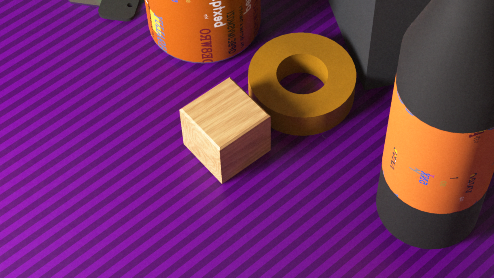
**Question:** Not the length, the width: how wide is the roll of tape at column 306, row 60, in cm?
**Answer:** 6.5 centimetres.

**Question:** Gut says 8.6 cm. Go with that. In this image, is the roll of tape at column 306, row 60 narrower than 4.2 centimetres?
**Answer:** No.

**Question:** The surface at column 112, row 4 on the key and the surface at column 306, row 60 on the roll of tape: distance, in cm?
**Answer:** 14.1 centimetres.

